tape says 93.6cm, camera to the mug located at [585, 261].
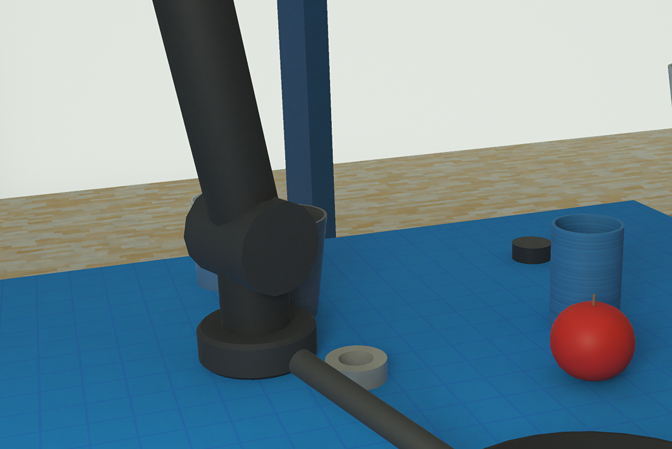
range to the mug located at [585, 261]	93.6cm.
